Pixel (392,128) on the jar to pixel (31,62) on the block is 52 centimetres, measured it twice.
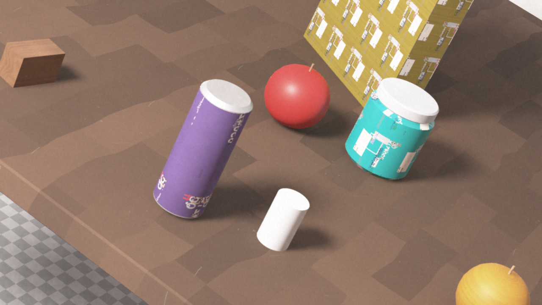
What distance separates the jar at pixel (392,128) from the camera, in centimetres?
171.5
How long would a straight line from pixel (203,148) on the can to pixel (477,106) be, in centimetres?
88.2
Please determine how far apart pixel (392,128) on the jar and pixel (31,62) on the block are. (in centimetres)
52
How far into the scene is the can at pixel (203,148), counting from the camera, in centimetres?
140.2
